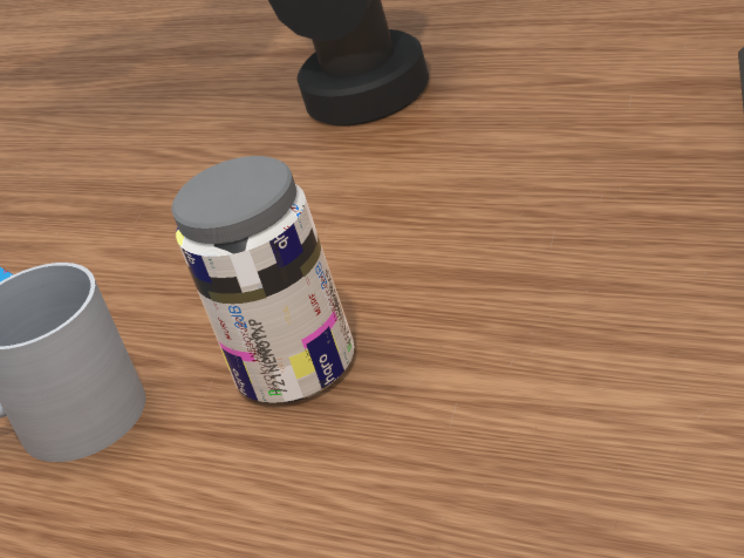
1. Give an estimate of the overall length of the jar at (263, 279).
Roughly 157 mm.
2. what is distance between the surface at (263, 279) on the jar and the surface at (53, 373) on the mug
Roughly 149 mm.
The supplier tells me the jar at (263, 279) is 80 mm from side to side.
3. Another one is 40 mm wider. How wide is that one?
120 mm.
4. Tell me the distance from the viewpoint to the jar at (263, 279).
Roughly 863 mm.
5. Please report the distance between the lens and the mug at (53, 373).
Roughly 900 mm.
